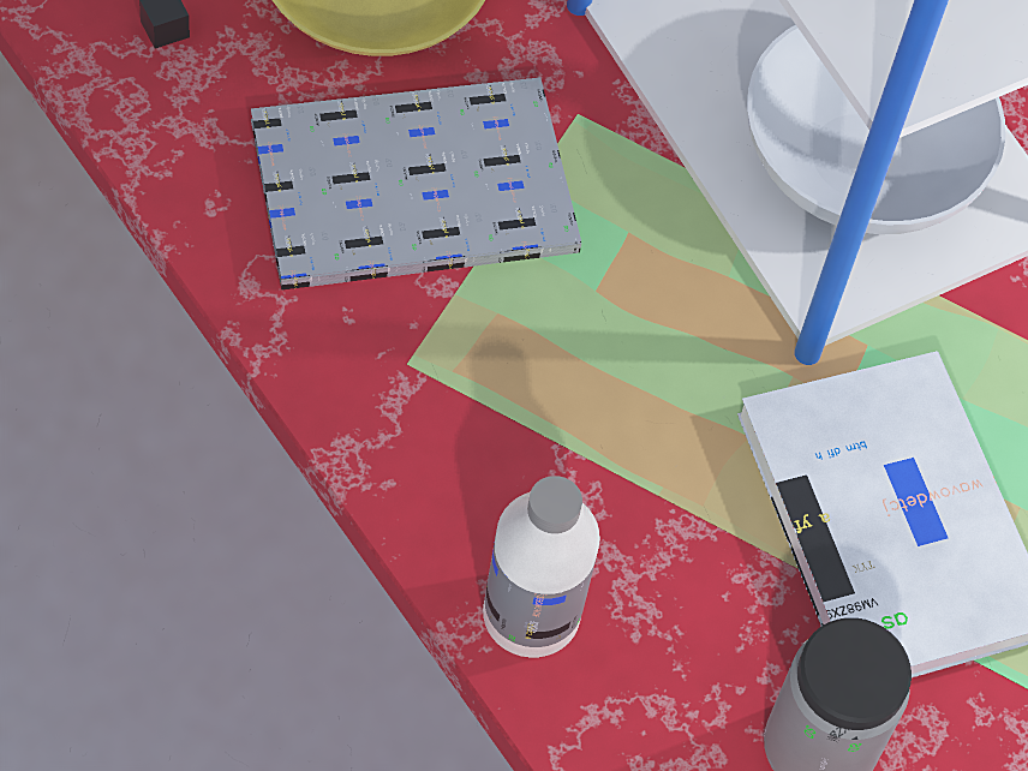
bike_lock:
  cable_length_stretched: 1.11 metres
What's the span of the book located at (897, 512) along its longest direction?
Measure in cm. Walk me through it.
Distance from the camera ≈ 168.3 cm
Opposite edges: (840, 375), (955, 665)
Apparent size = √((955 - 840)² + (665 - 375)²) = 312 px
Focal length ≈ 2670 px
Actual size = distance from the camera · apparent size / focal length = 168.3 · 312 / 2670 = 19.7 cm
